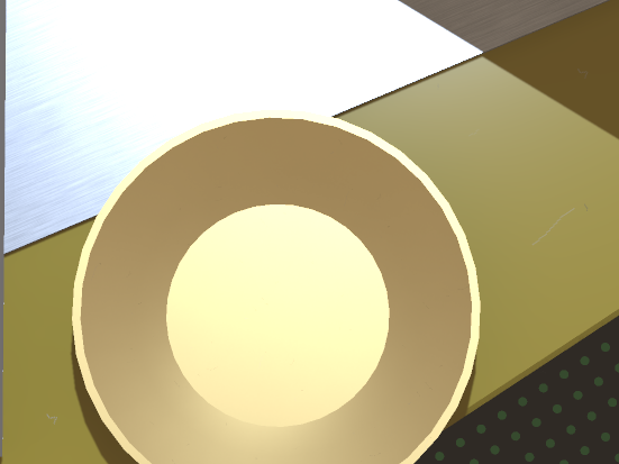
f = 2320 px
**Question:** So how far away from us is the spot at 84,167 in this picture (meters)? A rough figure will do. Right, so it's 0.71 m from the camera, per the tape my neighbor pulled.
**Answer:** 0.71

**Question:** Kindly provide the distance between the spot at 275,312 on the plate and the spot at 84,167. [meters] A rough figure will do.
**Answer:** 0.07

